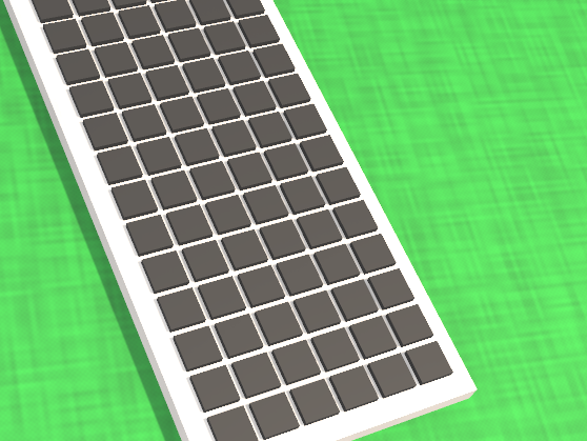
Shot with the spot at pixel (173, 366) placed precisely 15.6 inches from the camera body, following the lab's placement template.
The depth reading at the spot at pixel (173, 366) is 15.6 inches.
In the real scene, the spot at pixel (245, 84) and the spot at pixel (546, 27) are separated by 6.2 inches, point to point.
